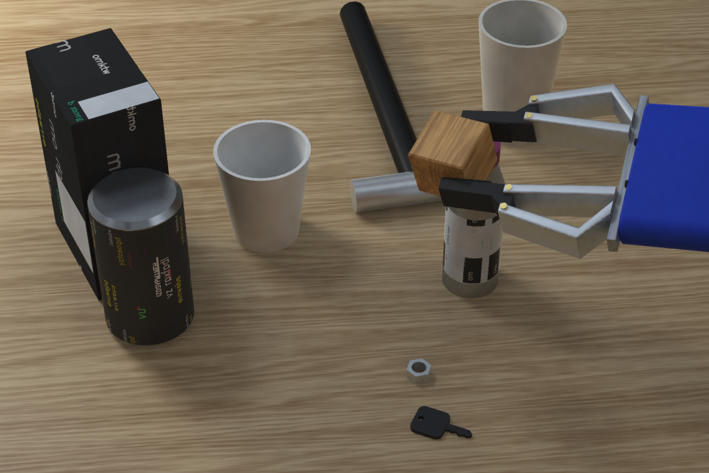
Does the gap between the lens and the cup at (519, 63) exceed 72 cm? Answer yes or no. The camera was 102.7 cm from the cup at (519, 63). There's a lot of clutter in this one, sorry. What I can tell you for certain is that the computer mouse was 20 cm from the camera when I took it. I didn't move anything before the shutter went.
Yes.
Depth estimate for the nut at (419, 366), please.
That's 91.8 cm.
